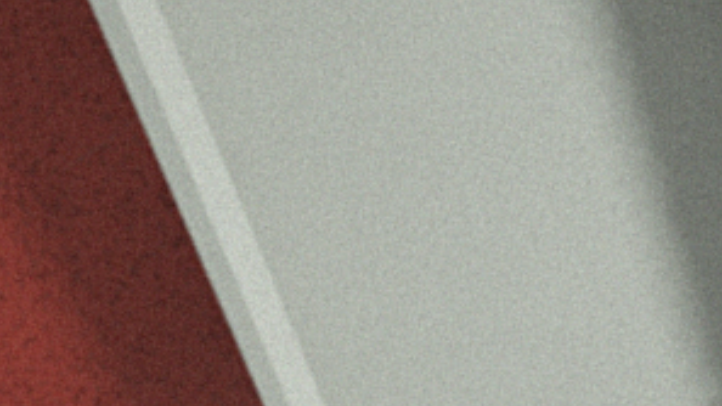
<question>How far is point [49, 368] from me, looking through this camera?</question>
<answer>0.352 m</answer>
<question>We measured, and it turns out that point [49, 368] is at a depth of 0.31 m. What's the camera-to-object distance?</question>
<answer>0.31 m</answer>
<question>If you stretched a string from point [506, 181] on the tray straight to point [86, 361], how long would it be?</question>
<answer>0.135 m</answer>
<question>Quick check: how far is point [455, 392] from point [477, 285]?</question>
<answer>0.034 m</answer>
